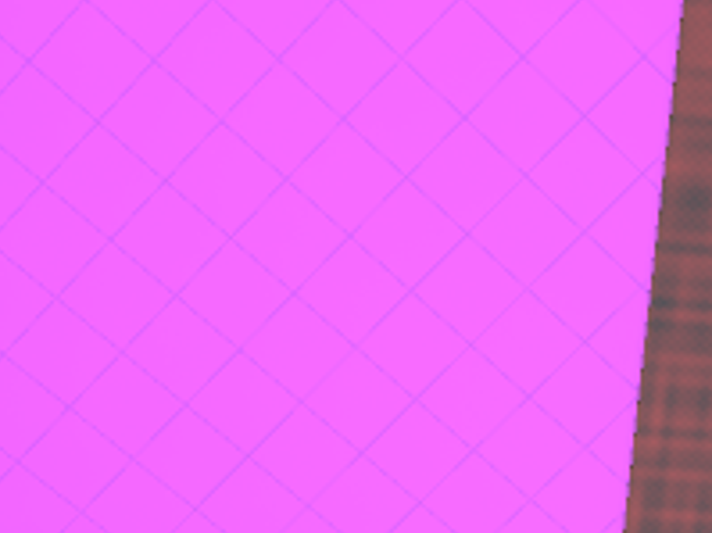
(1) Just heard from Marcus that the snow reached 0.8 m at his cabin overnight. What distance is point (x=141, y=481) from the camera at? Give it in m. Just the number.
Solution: 0.318
